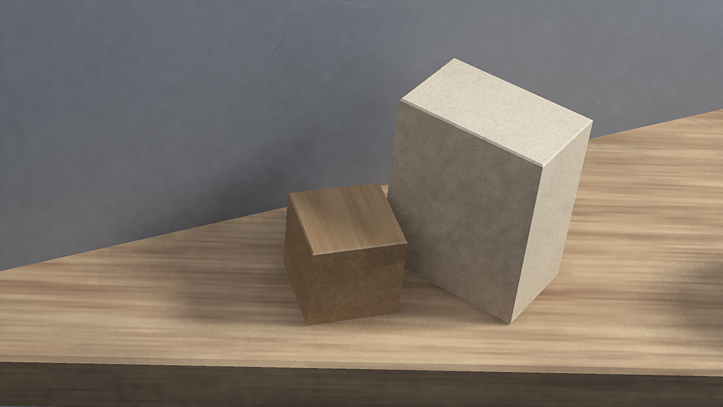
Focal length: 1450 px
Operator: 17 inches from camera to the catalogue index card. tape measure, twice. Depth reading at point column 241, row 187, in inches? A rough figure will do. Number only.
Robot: 26
